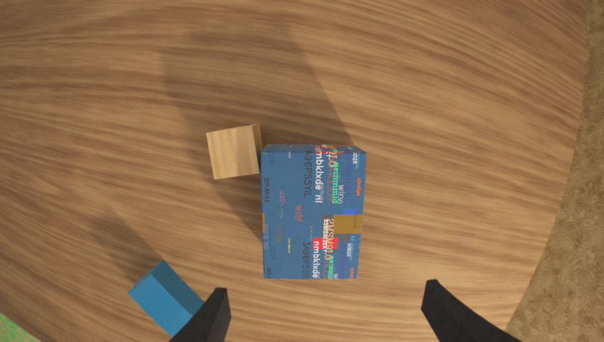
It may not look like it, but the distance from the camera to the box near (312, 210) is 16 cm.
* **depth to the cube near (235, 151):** 16.4 cm
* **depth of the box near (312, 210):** 16 cm
